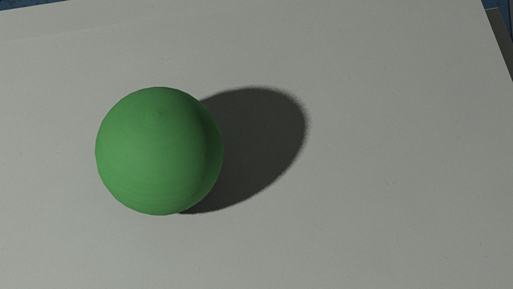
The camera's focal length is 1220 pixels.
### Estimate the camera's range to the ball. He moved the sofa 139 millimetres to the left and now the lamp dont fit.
The ball has a depth from the camera of 358 millimetres.

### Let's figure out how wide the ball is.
The span of the ball from edge to edge is 39 millimetres.

